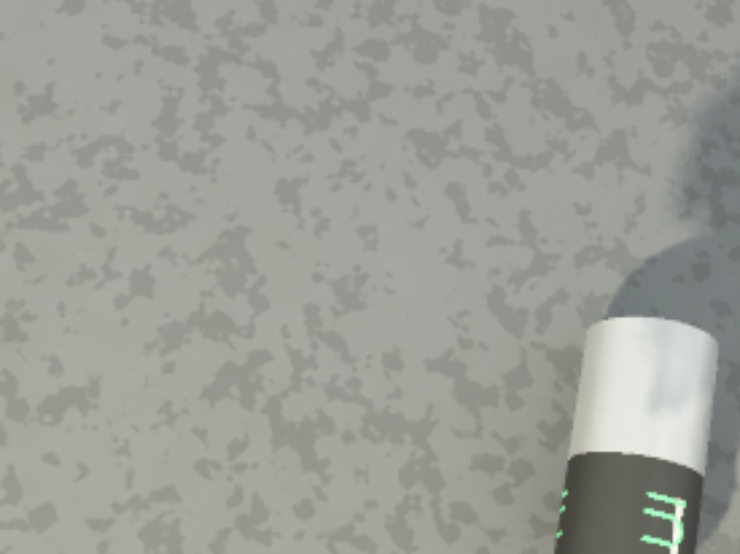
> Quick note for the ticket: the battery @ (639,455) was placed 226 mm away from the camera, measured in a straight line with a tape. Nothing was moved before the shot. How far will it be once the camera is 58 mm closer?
168 mm
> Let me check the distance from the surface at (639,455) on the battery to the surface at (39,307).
around 124 mm
